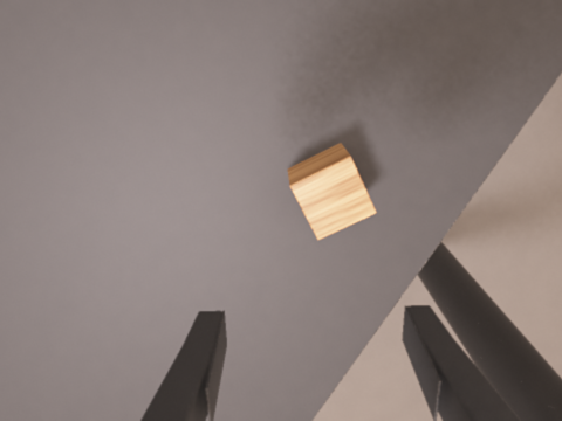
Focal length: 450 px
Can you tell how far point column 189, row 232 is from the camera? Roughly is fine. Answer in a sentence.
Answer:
Measured from the camera, point column 189, row 232 is 13 inches away.
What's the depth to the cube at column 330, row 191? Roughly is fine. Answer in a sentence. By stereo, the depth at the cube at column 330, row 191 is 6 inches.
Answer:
The cube at column 330, row 191 is at a depth of 6 inches.
